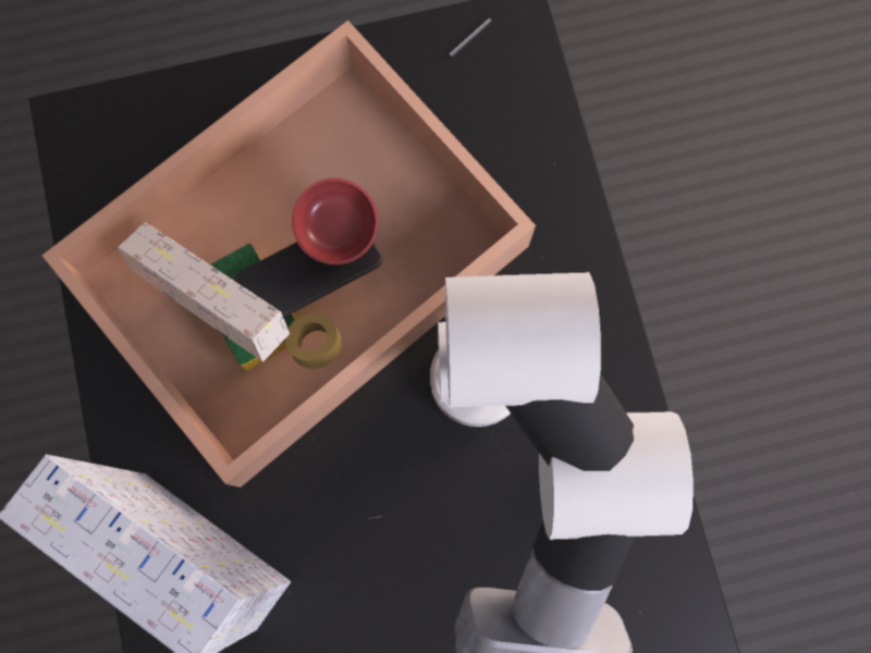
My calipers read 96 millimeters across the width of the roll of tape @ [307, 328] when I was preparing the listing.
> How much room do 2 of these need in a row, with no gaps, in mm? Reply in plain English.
Going by the figure you gave, it's 192 millimeters.
